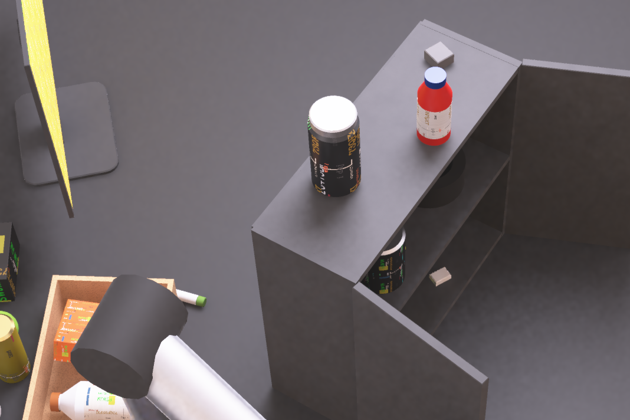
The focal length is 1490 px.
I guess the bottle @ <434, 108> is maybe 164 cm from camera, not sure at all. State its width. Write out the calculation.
Distance from the camera ≈ 207.9 cm
Opposite edges: (417, 105), (451, 106)
Size in pixels = √((451 − 417)² + (106 − 105)²) = 34 px
Real size = distance from the camera × size in pixels ÷ focal length = 207.9 × 34 ÷ 1490 = 4.7 cm
